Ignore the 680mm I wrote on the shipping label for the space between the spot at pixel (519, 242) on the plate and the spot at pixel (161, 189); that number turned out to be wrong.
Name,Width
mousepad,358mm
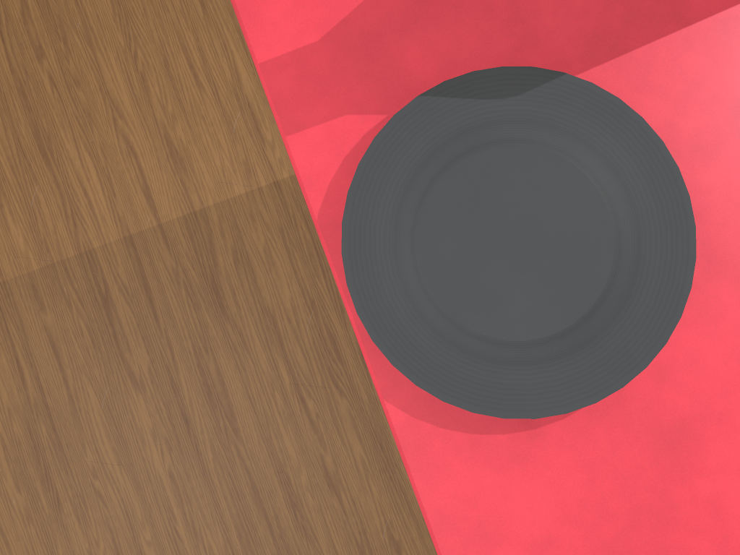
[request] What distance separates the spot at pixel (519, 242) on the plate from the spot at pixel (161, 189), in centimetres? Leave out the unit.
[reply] 92.3
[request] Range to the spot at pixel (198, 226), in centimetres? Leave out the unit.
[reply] 133
